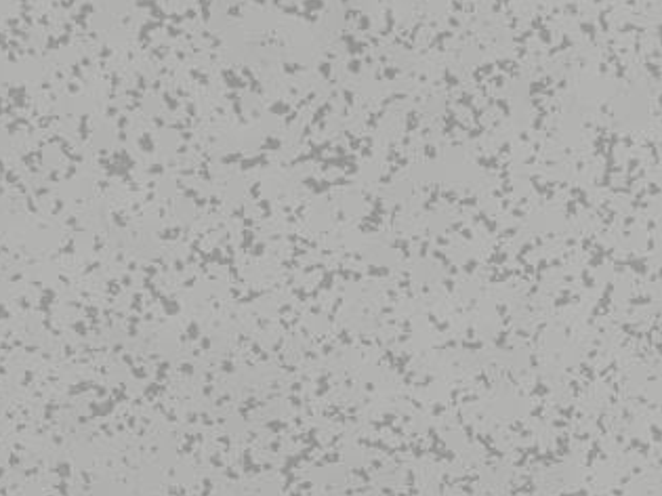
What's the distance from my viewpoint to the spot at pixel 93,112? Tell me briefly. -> 0.173 m.
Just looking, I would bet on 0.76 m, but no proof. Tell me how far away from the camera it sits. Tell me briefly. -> 0.173 m or so.
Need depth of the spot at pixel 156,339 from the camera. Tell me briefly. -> About 0.183 m from the camera.
